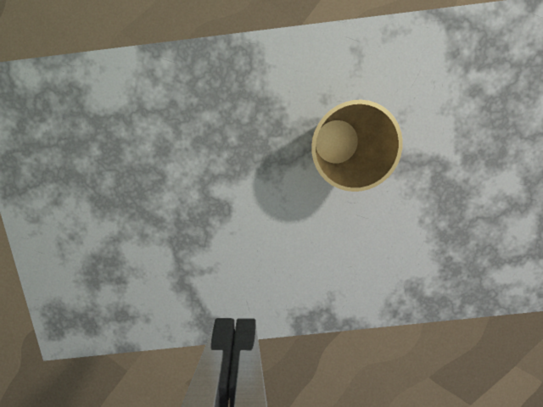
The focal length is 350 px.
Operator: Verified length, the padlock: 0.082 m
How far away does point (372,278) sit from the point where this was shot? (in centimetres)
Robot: 38.7
